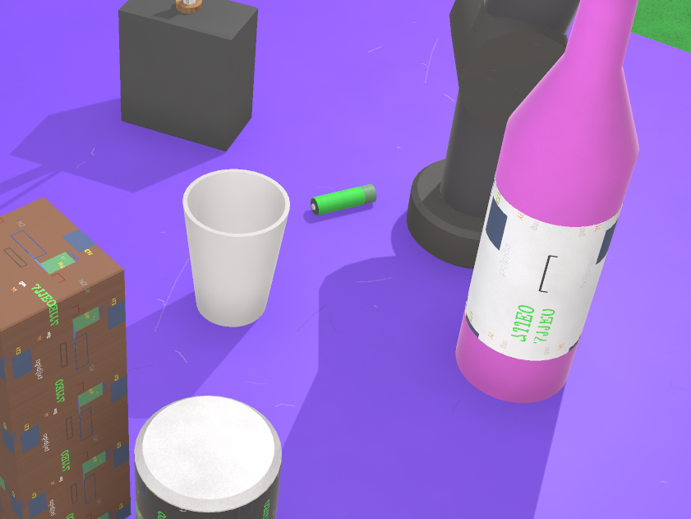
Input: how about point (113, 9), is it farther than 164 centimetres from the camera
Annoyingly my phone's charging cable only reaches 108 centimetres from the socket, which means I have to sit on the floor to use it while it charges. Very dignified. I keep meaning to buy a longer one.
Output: No.
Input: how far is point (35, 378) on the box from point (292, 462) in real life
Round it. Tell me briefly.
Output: Just about 22 centimetres.
